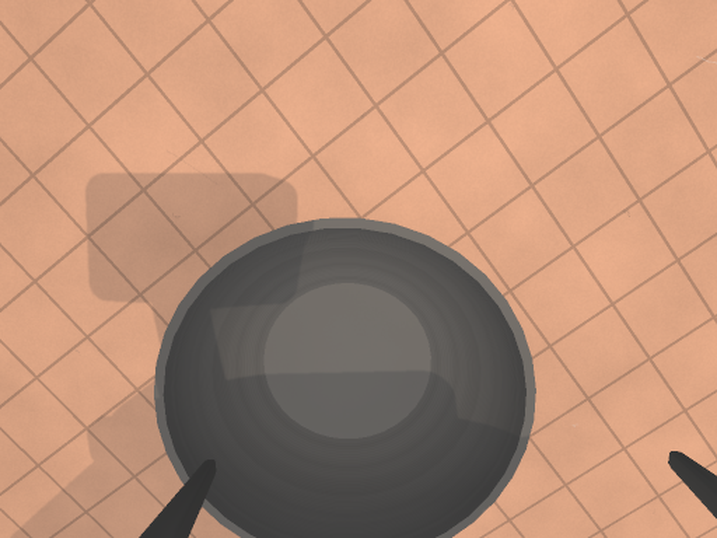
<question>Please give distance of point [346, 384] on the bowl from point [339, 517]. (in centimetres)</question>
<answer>4.7 centimeters.</answer>
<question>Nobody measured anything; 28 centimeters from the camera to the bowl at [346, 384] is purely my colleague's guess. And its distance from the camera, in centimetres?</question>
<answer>18.9 centimeters.</answer>
